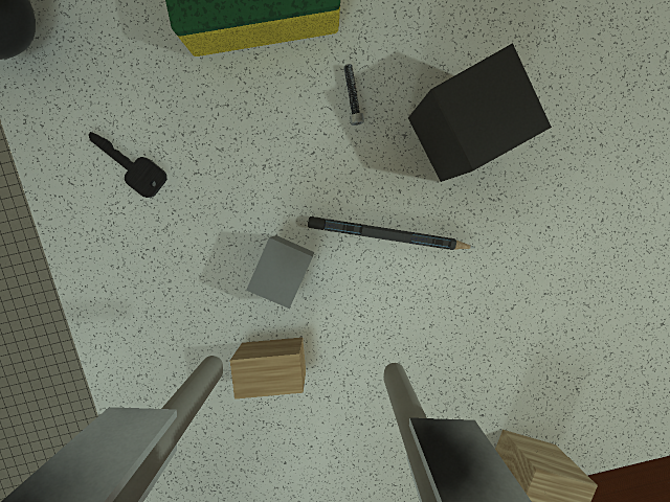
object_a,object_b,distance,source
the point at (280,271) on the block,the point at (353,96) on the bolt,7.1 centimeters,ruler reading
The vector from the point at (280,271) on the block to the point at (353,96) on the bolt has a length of 7.1 centimeters.
